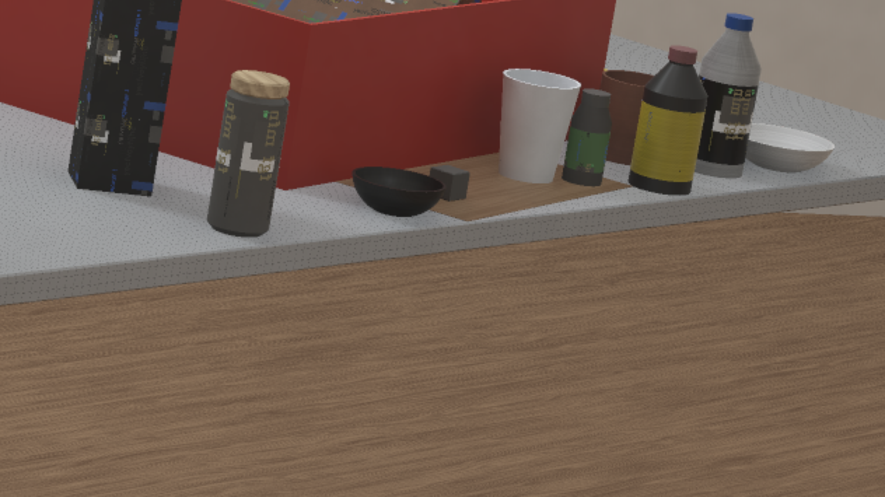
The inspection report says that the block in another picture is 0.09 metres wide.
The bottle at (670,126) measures 0.06 metres across.
